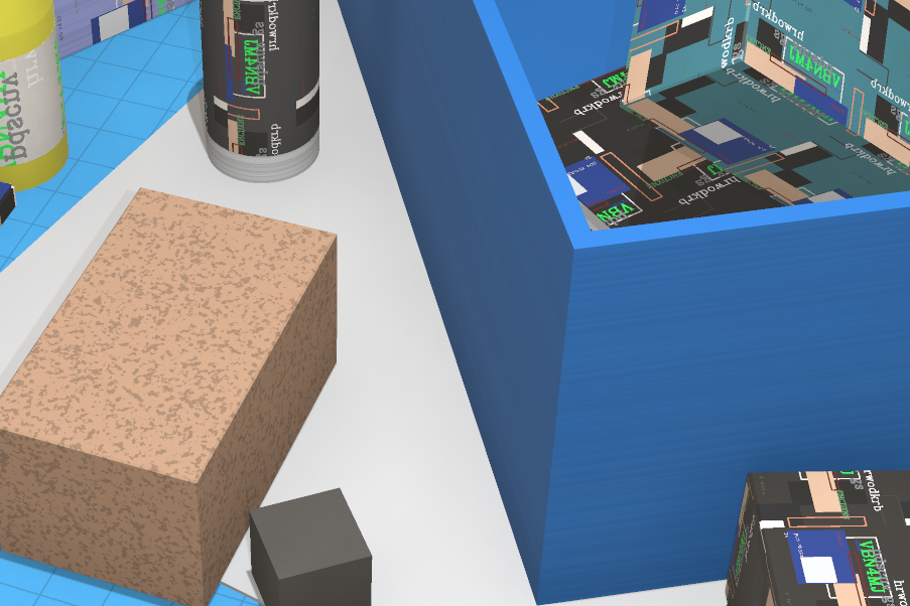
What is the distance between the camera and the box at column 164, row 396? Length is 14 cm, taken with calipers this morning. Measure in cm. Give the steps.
Physical size = 14.0 cm, as given
Edges: (65, 569), (254, 214)
Apparent size = √((254 - 65)² + (569 - 214)²) = 402 px
Focal length ≈ 2190 px
Distance from the camera = focal length · physical size / apparent size = 2190 · 14.0 / 402 = 76.3 cm
